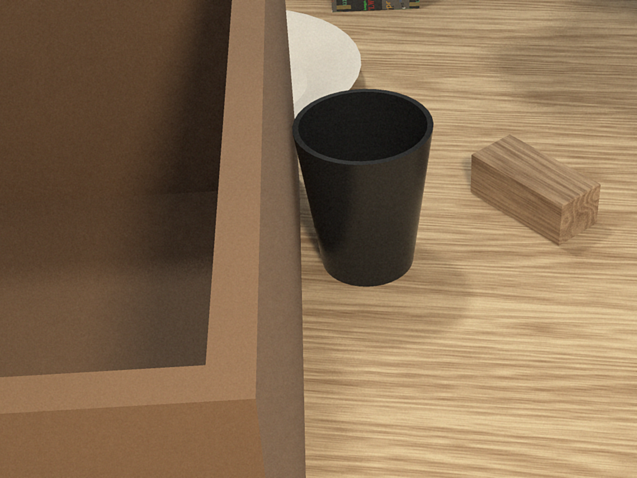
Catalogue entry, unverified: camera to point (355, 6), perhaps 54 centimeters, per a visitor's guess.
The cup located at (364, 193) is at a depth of 58 centimeters.
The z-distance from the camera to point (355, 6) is 87 centimeters.
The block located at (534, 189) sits 64 centimeters from the camera.
